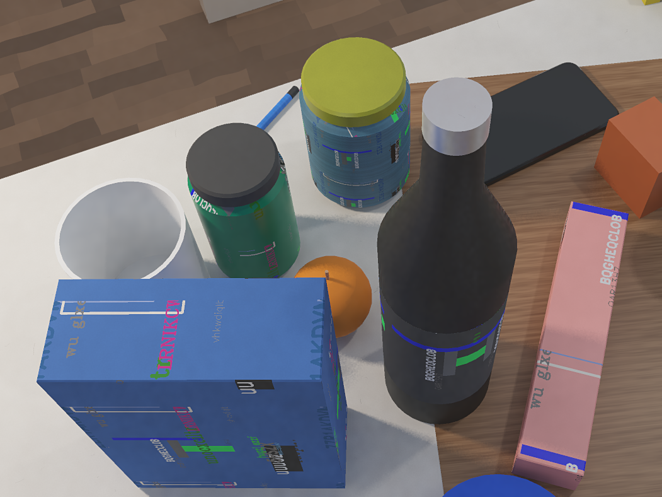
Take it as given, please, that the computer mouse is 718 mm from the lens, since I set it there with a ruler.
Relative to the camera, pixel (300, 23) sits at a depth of 2088 mm.
